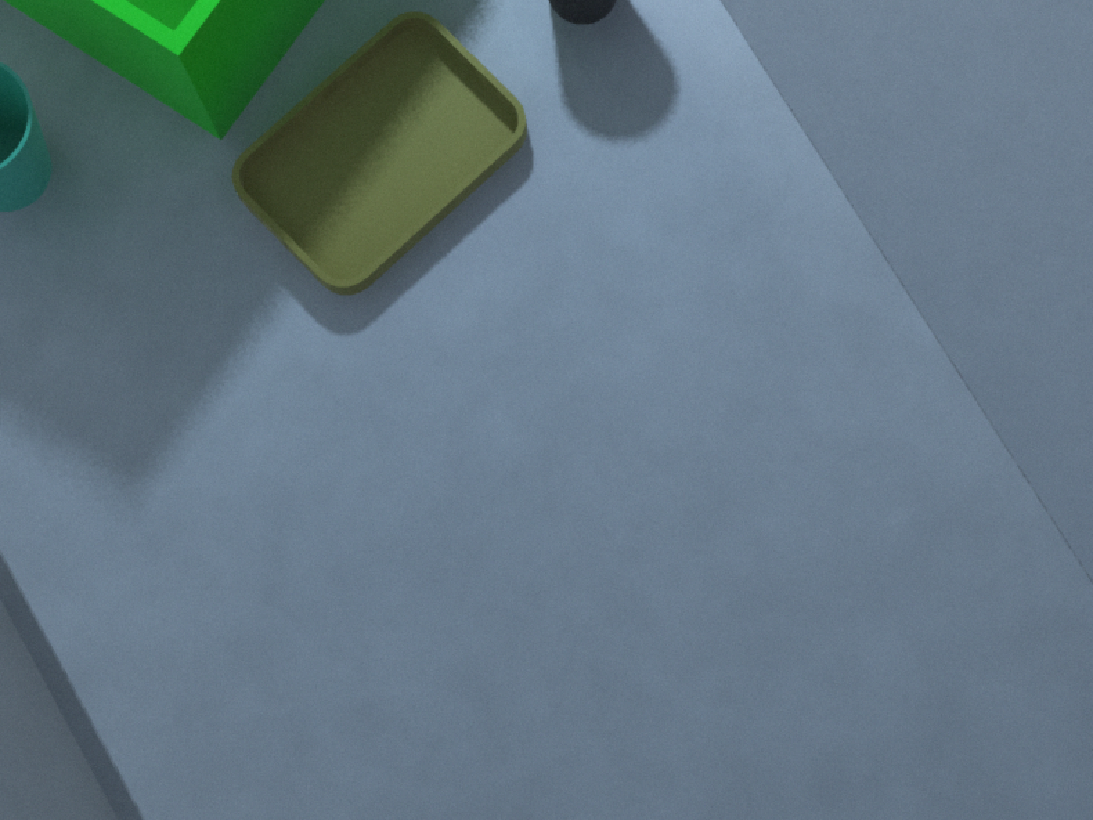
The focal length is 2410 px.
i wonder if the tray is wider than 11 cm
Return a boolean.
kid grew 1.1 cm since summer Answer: true
